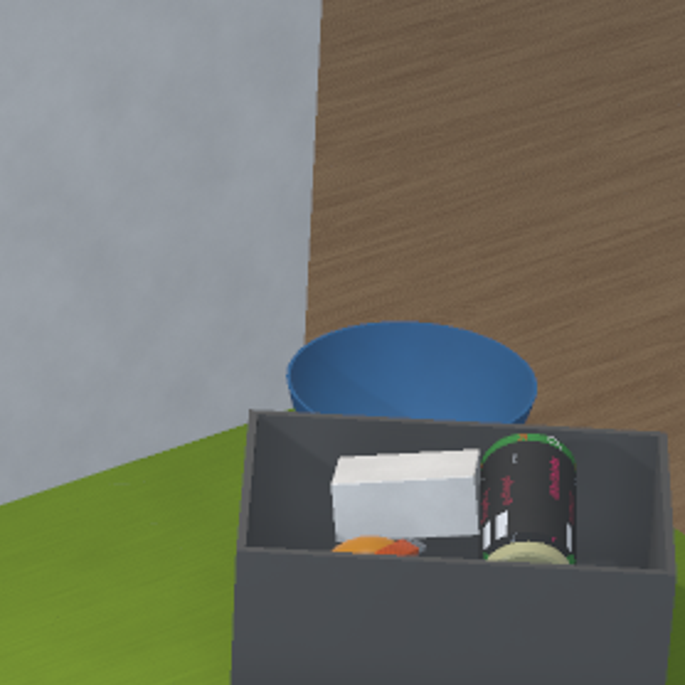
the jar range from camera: 3.2m
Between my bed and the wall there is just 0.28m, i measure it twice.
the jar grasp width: 0.07m
